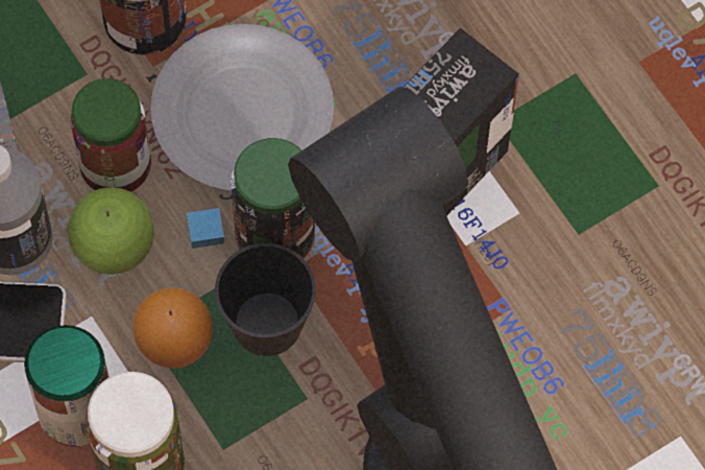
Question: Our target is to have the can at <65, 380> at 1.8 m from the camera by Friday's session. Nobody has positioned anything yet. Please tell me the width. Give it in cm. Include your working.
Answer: Depth ≈ 227.3 cm
Endpoints: (31, 395), (108, 376)
Size in pixels = √((108 - 31)² + (395 - 376)²) = 79 px
Focal length ≈ 2810 px
True size = depth × size in pixels / focal length = 227.3 × 79 / 2810 = 6.4 cm
